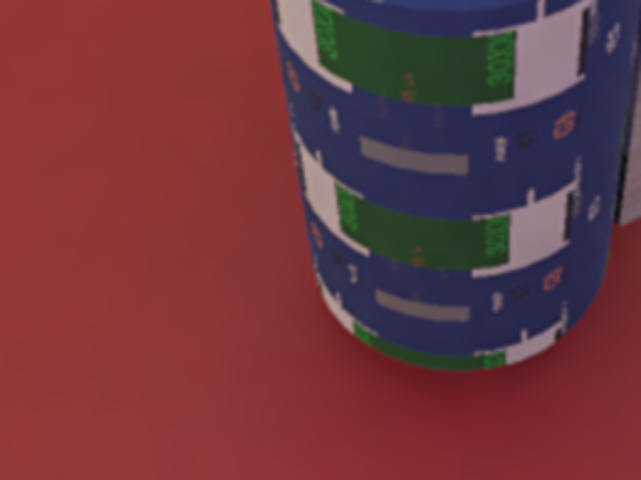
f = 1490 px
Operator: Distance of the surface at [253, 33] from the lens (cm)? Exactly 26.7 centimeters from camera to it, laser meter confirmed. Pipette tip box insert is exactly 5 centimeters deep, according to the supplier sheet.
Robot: The surface at [253, 33] is at a depth of 26.7 cm.
